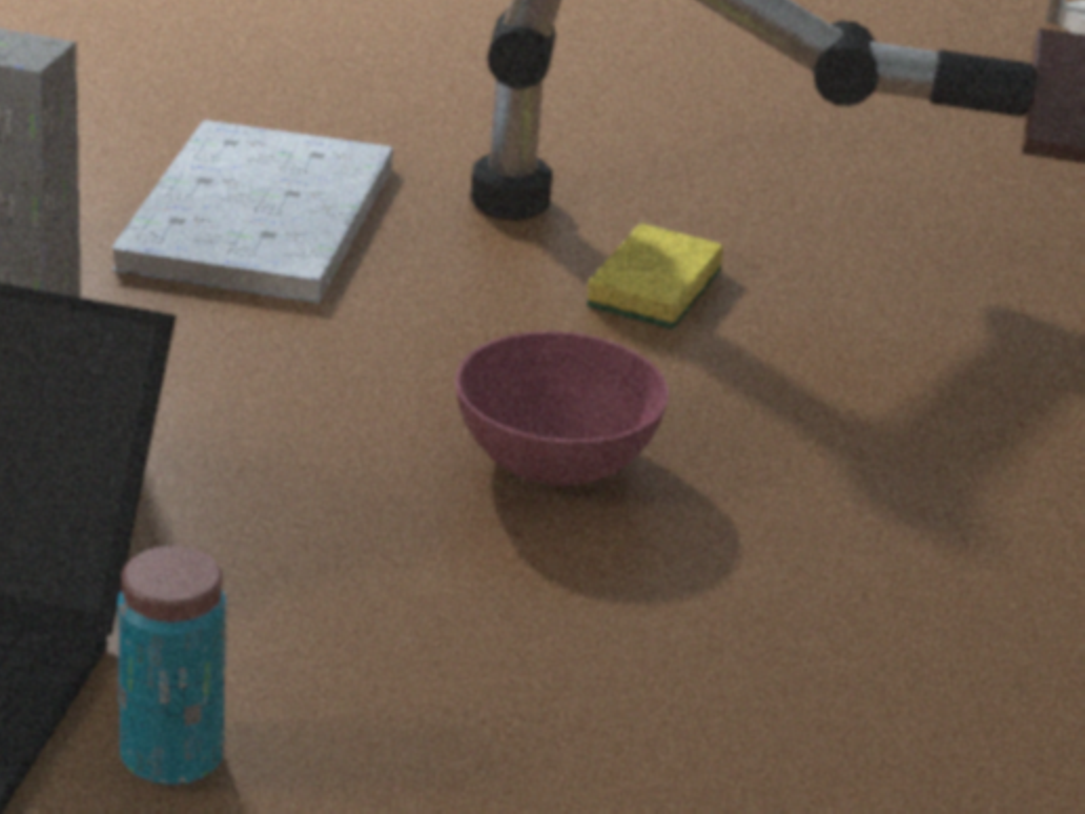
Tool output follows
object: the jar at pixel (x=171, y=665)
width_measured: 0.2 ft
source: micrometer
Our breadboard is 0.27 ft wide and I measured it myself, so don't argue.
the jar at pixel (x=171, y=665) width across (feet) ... 0.2
